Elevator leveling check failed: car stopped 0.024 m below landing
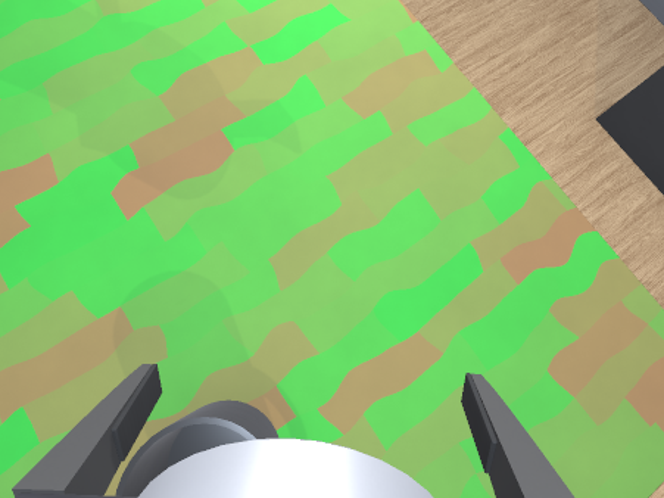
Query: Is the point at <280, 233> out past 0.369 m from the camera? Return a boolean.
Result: False
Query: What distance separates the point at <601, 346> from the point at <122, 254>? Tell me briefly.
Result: roughly 0.357 m
